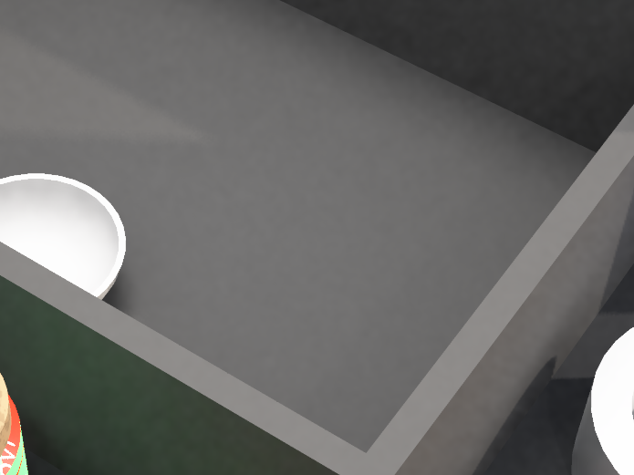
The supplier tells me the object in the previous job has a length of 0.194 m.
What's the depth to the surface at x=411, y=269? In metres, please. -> Somewhere near 0.797 m.
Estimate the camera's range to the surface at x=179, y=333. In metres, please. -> Depth: 0.768 m.
